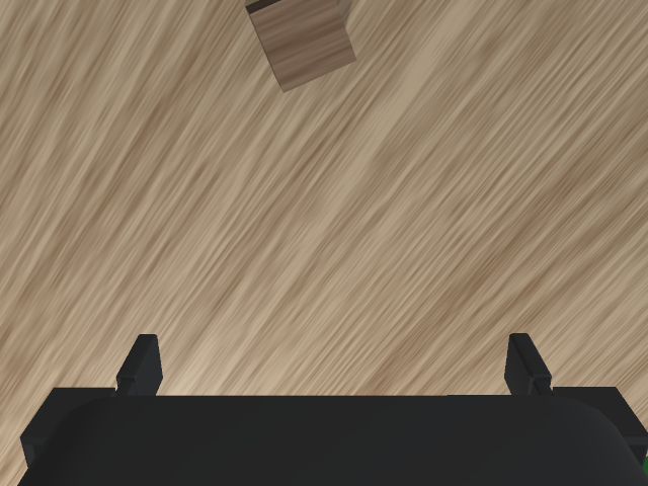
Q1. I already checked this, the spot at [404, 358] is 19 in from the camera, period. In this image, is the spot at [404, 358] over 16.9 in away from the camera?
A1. yes

